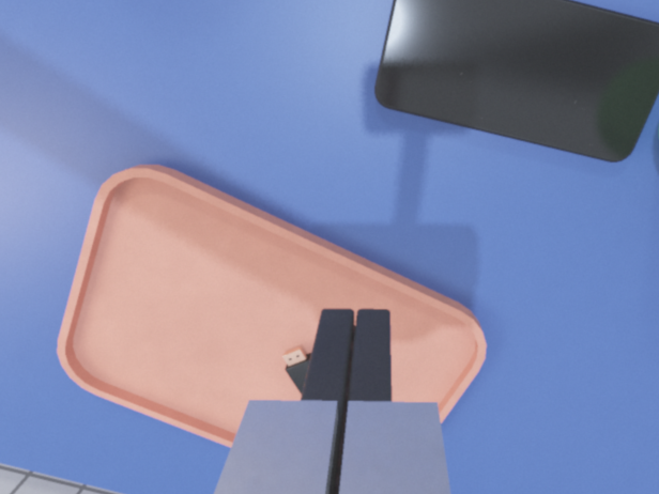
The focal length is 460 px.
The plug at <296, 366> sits 12.6 in from the camera.
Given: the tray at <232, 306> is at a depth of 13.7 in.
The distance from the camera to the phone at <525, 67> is 10 in.
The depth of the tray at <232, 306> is 13.7 in.
